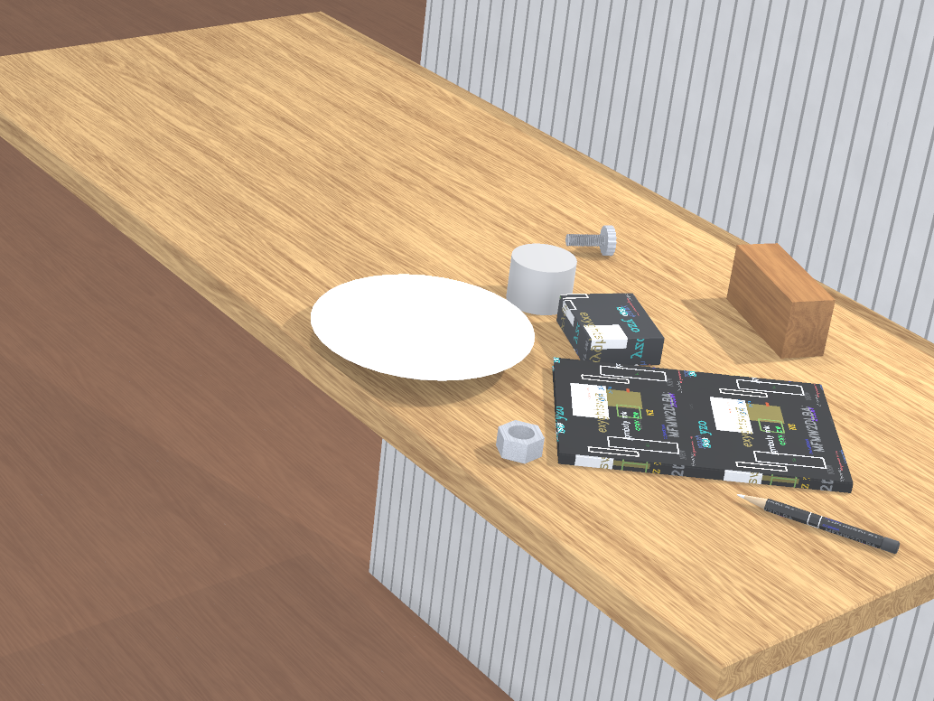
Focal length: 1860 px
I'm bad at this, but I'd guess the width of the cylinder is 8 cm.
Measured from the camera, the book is 148 cm away.
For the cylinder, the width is 6 cm.
